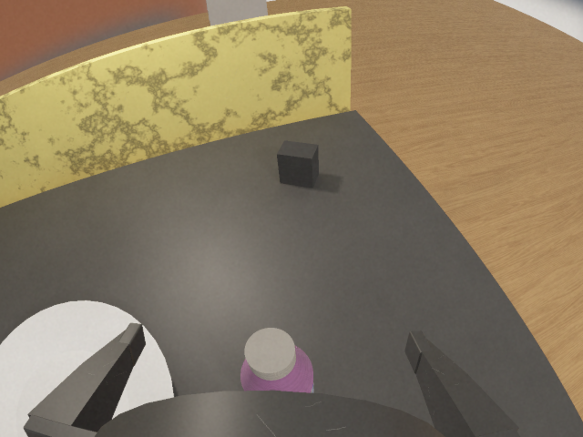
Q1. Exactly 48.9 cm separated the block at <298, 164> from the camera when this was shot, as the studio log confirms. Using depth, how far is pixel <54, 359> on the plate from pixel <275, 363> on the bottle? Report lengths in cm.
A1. Roughly 31 centimetres.

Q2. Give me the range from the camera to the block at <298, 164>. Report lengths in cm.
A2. 48.9 centimetres.

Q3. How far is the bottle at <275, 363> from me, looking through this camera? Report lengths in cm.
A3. Roughly 19.7 centimetres.

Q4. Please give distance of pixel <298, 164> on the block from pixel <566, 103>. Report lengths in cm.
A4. Roughly 248.1 centimetres.

